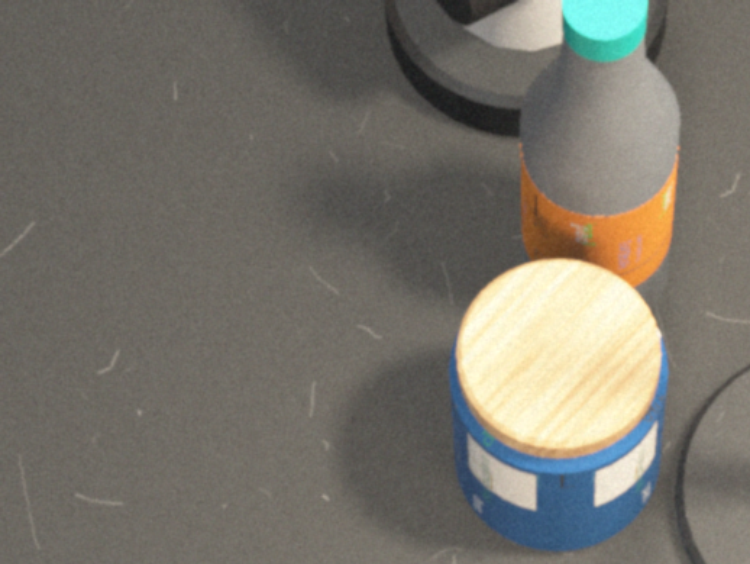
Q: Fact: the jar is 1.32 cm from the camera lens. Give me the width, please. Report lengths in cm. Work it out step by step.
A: 1.32 cm can't be right, so I'll go by the picture.
Depth ≈ 132.4 cm
Edge pixels: (452, 405), (663, 405)
Apparent size = 663 − 452 = 211 px
Focal length ≈ 3510 px
True size = depth × apparent size / focal length = 132.4 × 211 / 3510 = 8.0 cm
